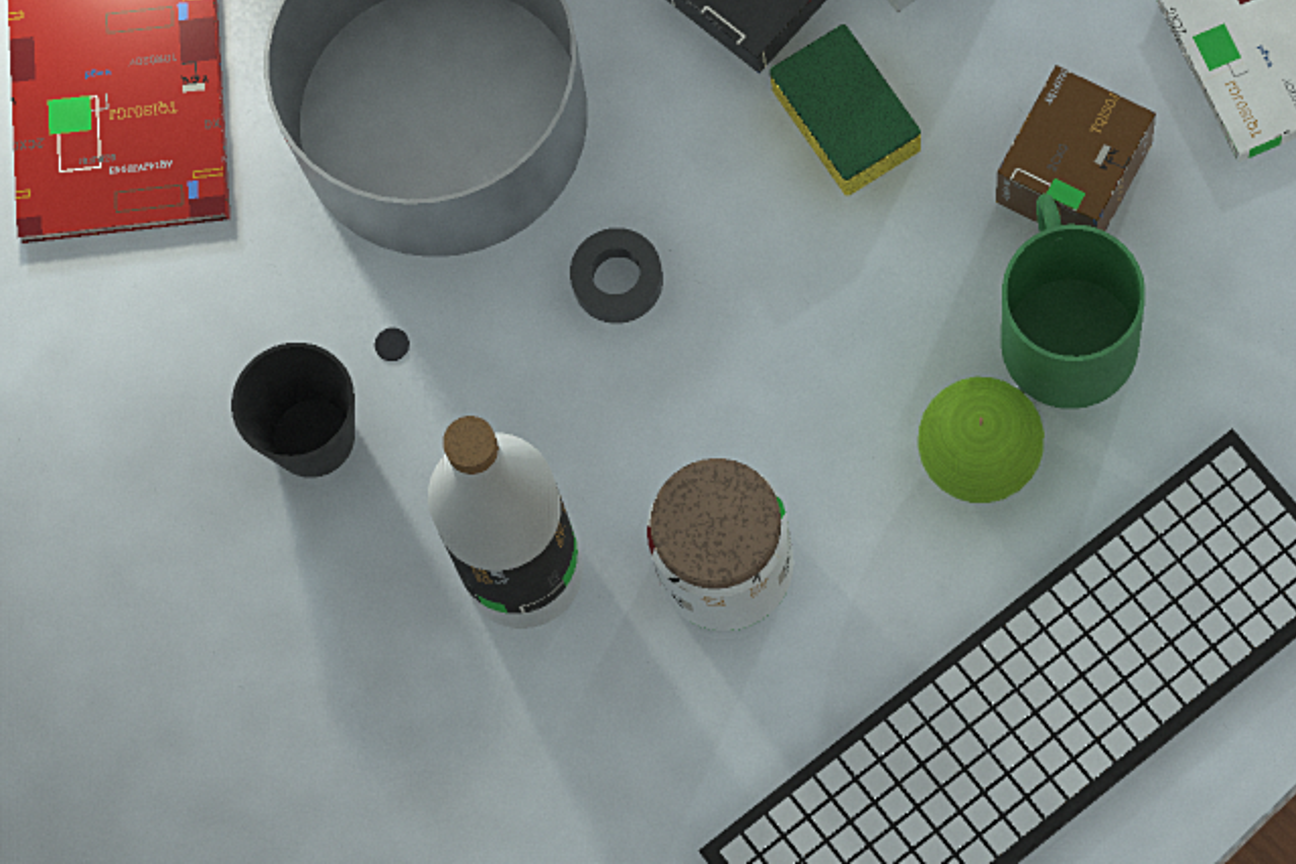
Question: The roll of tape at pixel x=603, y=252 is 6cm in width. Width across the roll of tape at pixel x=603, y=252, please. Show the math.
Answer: Real size ≈ 6.0 cm (as stated)
No estimate is needed, so the answer is 6.0 cm.
